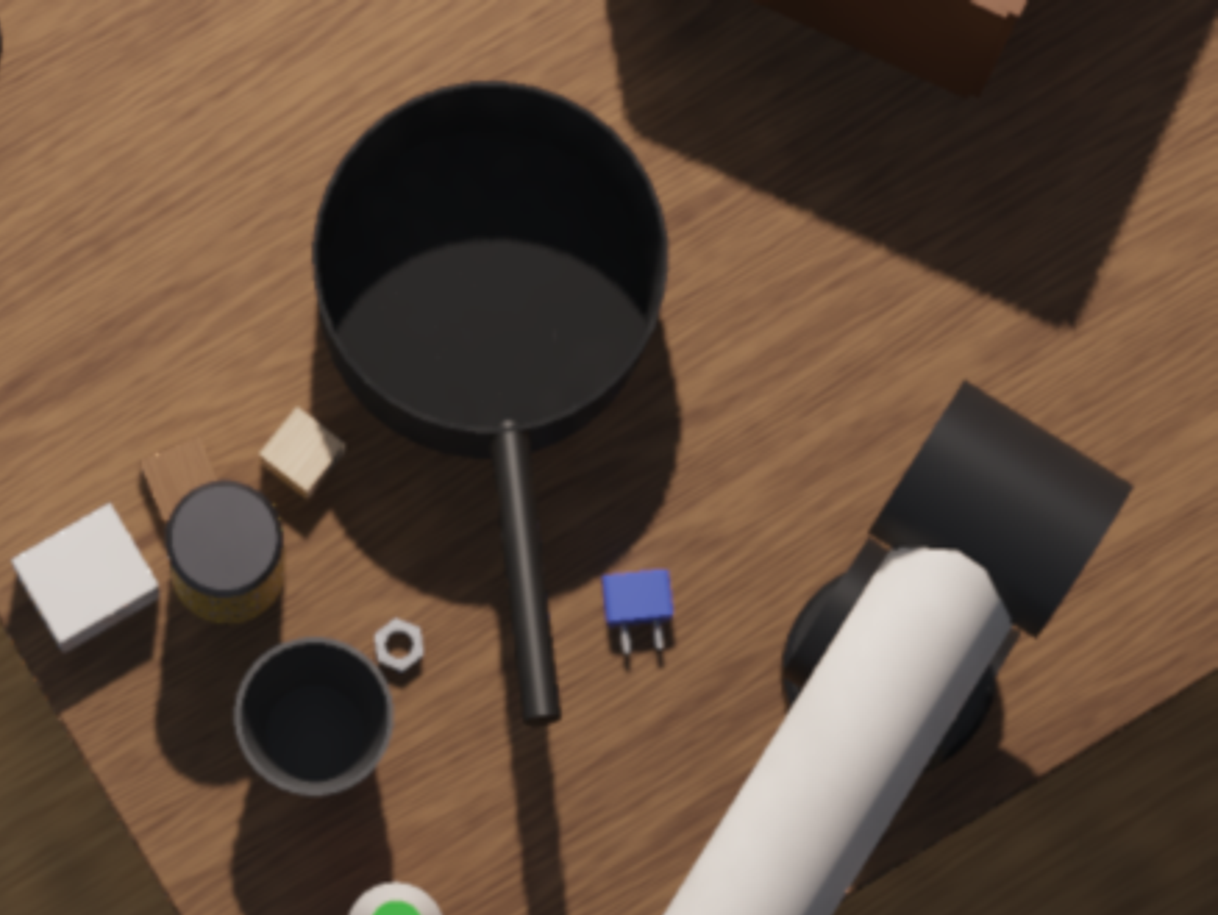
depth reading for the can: 11.5 ft
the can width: 0.2 ft
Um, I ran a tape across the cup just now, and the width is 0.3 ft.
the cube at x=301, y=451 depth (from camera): 12.1 ft
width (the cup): 0.3 ft
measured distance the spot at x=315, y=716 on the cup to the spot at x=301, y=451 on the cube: 0.5 ft
